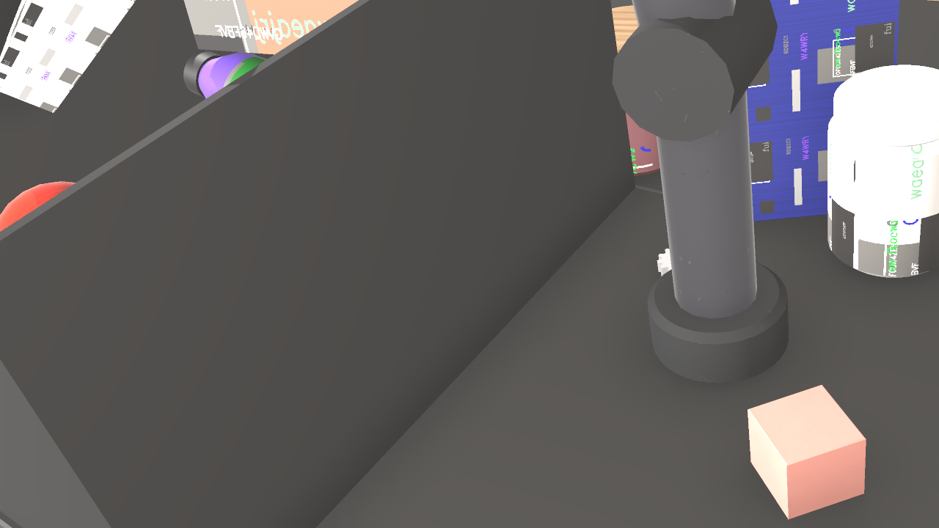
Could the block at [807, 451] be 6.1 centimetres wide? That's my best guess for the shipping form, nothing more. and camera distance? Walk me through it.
True span ≈ 5.2 cm
Opposite edges: (755, 468), (861, 433)
Span in pixels = √((861 − 755)² + (468 − 433)²) = 112 px
Focal length ≈ 990 px
Distance = focal length × true span / span in pixels = 990 × 5.2 / 112 = 46.0 cm
